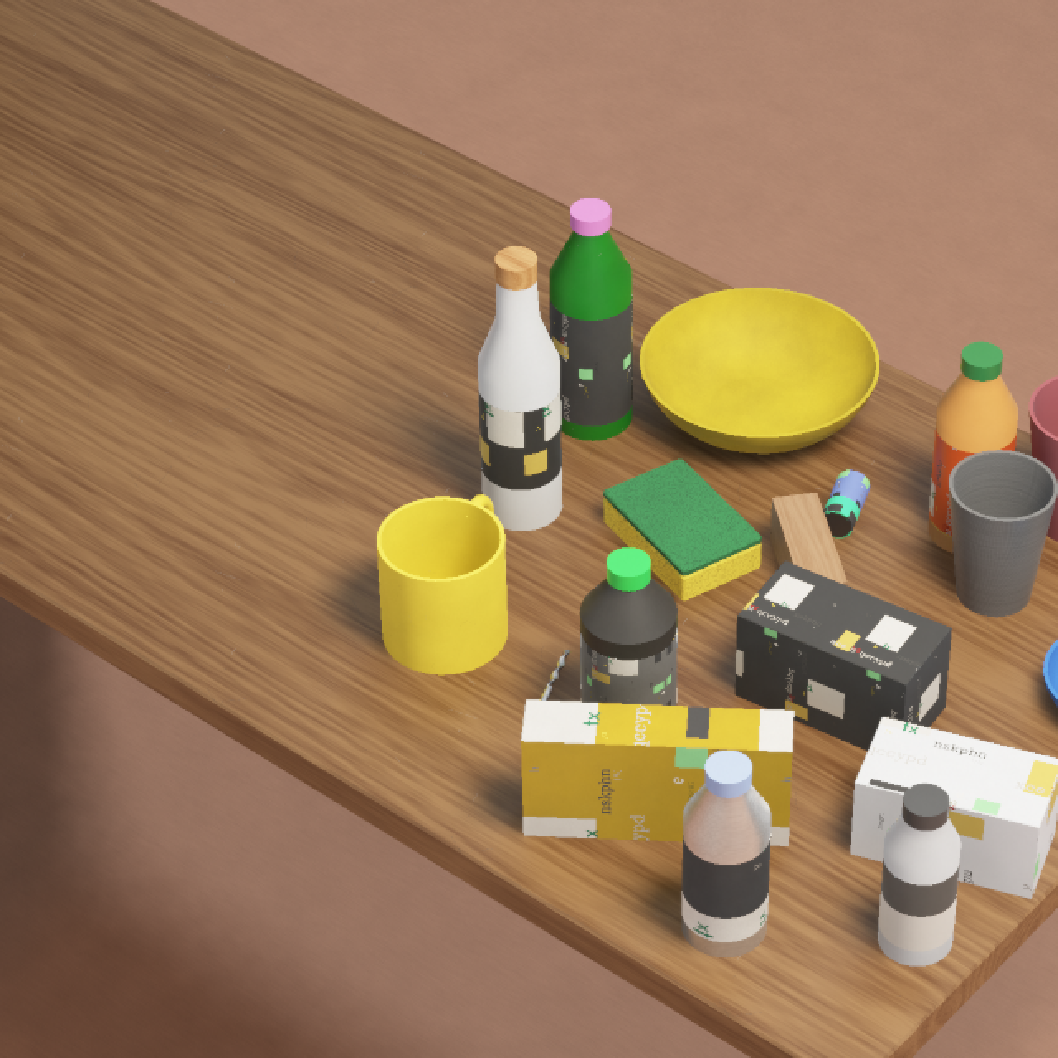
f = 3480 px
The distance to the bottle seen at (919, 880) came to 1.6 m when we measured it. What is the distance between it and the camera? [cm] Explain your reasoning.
Depth ≈ 160.0 cm (given)
So the depth is 160.0 cm.
